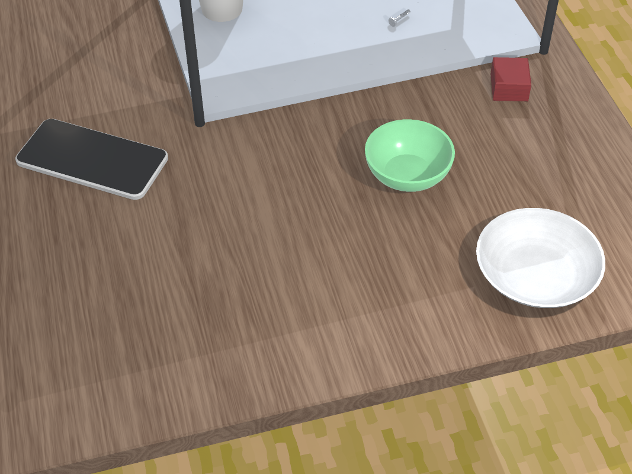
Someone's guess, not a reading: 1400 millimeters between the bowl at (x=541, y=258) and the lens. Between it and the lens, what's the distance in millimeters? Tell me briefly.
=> The camera sees the bowl at (x=541, y=258) at a depth of 1125 millimeters.
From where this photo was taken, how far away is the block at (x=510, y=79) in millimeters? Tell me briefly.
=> The z-distance from the camera to the block at (x=510, y=79) is 1267 millimeters.
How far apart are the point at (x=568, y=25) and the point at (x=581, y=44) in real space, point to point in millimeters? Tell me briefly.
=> Between the point at (x=568, y=25) and the point at (x=581, y=44), the distance is 67 millimeters.
